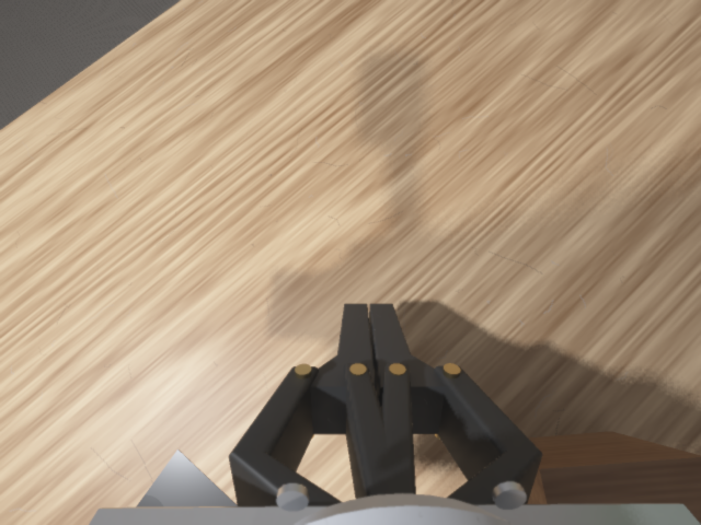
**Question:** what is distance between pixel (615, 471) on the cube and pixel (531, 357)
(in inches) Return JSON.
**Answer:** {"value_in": 2.2}

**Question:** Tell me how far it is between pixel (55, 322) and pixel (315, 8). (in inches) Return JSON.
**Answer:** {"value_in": 9.4}

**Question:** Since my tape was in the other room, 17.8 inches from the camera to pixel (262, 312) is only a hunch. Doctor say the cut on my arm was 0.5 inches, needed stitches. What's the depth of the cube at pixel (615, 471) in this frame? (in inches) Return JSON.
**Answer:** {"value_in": 4}

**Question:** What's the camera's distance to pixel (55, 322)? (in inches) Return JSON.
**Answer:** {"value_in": 7.2}

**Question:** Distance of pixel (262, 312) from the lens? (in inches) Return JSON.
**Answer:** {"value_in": 6.8}

